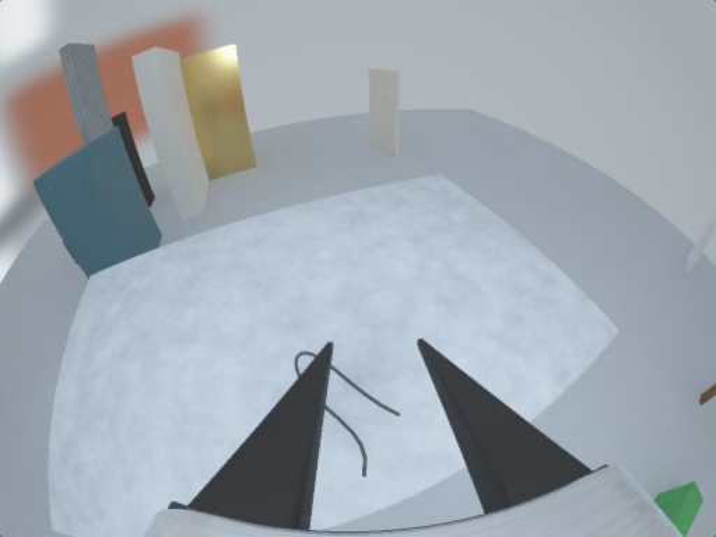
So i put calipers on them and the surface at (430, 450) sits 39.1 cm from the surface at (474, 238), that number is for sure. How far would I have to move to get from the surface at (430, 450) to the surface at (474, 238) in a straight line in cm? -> 39.1
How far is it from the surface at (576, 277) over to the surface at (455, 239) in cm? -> 112.8
